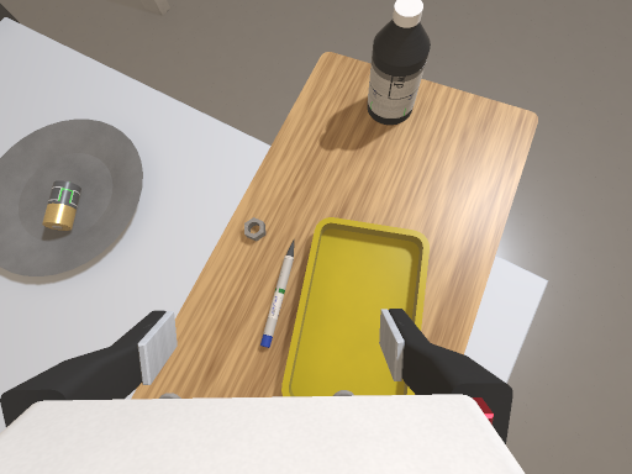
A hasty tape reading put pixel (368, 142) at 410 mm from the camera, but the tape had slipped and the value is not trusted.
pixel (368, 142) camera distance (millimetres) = 503
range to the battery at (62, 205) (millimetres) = 470
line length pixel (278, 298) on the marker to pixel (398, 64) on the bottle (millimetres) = 308
